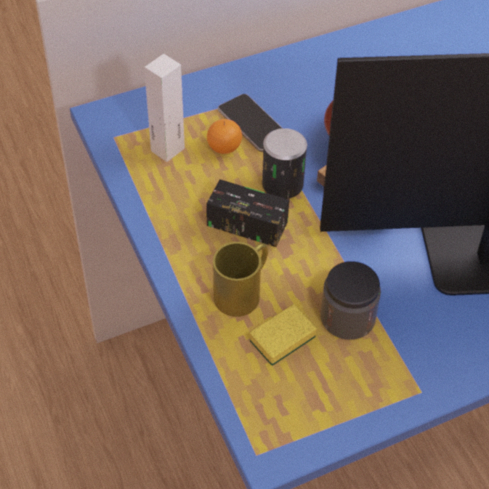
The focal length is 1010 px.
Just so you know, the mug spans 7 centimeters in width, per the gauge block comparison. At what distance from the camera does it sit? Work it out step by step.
True size: about 7.0 cm (given)
Opposite edges: (213, 279), (259, 279)
Apparent size = 259 - 213 = 46 px
Distance = focal length * true size / apparent size = 1010 * 7.0 / 46 = 153.7 cm
